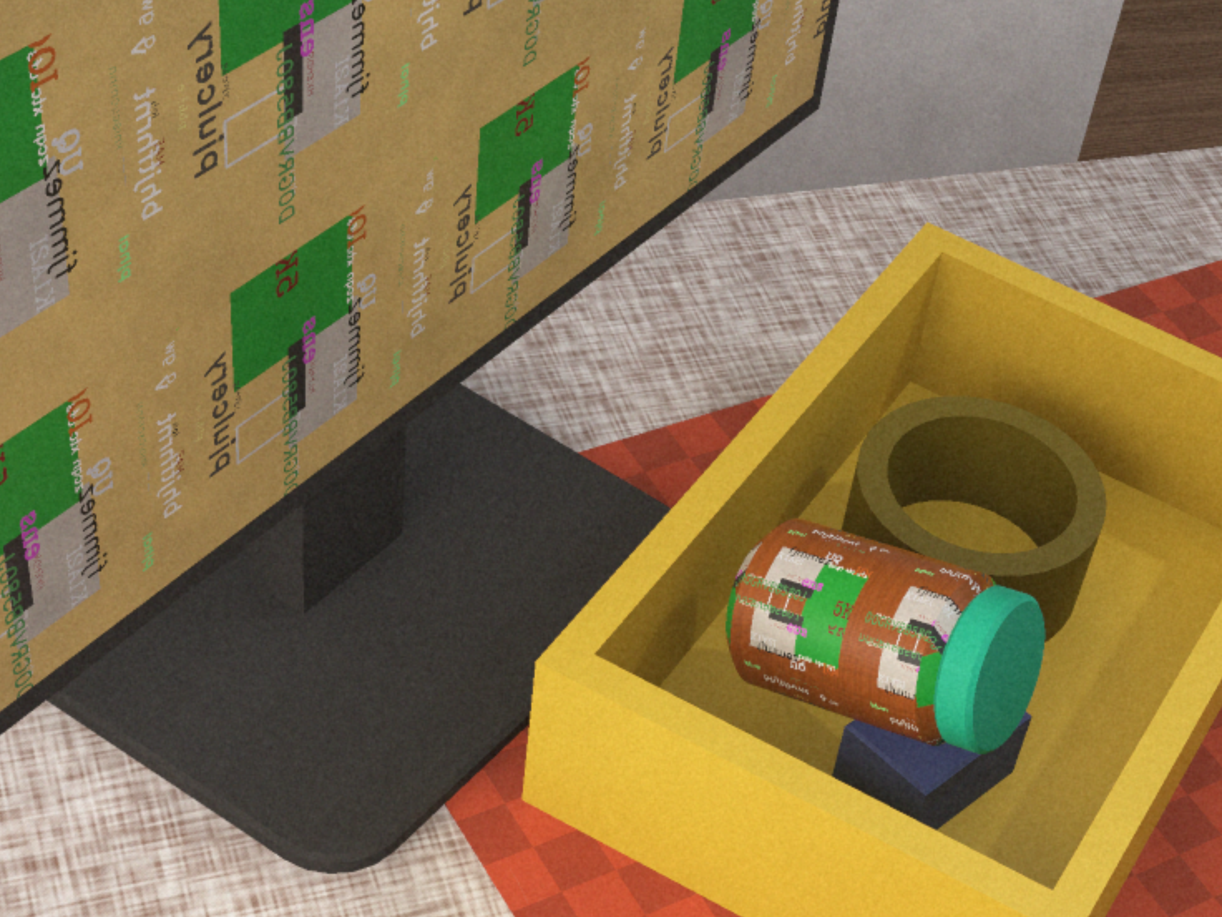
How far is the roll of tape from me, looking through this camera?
944mm
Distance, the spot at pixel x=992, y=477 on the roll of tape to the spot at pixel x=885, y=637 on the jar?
178mm
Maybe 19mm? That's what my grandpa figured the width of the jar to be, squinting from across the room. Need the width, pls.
61mm
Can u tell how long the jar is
112mm
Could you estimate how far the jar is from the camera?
784mm
